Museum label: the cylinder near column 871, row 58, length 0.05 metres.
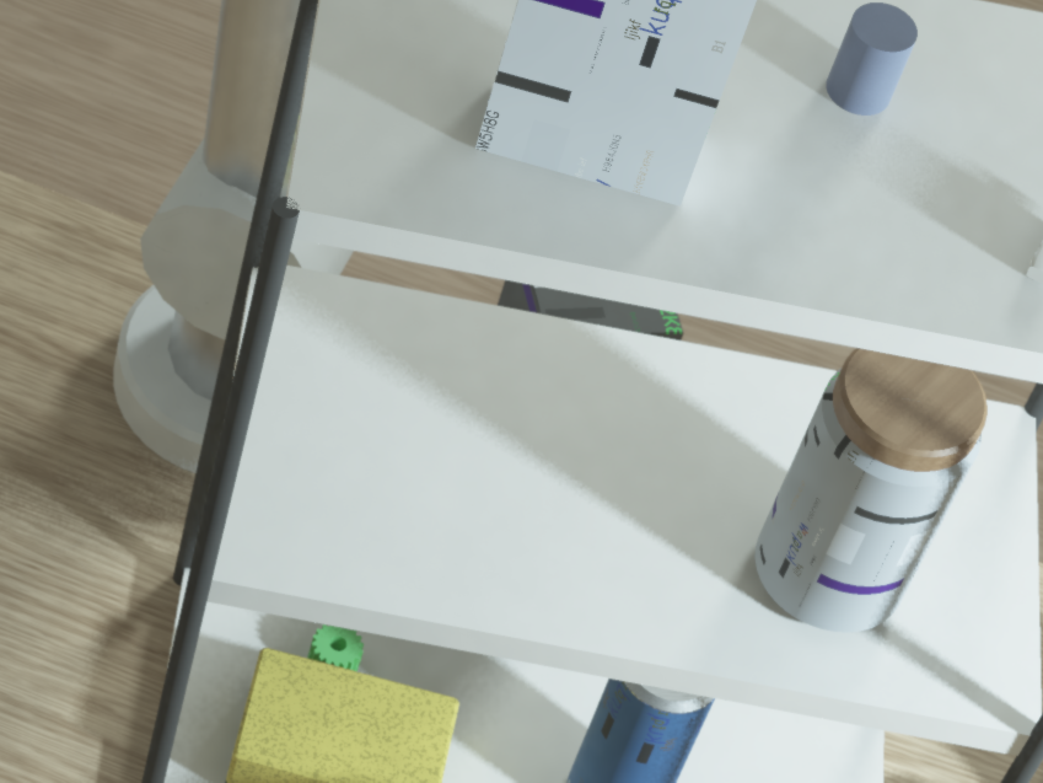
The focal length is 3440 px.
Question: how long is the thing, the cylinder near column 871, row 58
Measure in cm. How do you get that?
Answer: Physical size = 5.0 cm (your figure)
So the length is 5.0 cm.
